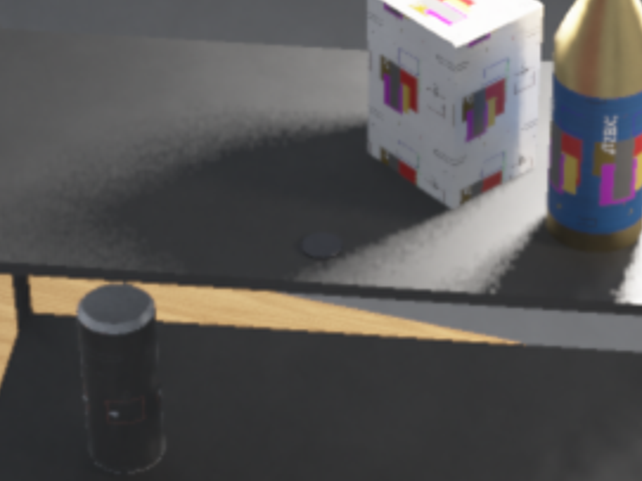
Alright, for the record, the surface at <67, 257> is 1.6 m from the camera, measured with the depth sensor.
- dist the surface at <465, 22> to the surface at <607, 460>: 0.4 m
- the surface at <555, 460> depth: 1.8 m
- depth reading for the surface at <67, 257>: 1.6 m
